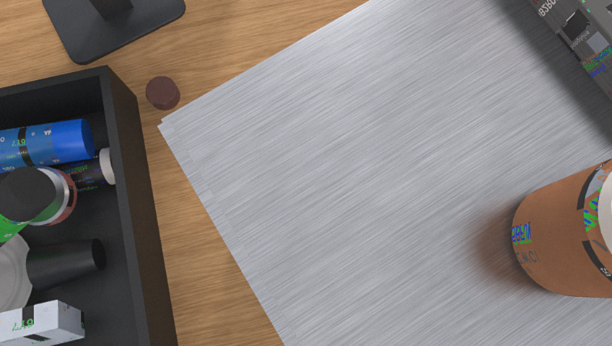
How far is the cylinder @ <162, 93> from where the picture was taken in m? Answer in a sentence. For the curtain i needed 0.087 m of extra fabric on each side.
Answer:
The distance from the camera to the cylinder @ <162, 93> is 0.769 m.
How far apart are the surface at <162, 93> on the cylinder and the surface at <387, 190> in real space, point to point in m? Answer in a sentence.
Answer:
A straight line from the surface at <162, 93> on the cylinder to the surface at <387, 190> would be 0.534 m long.
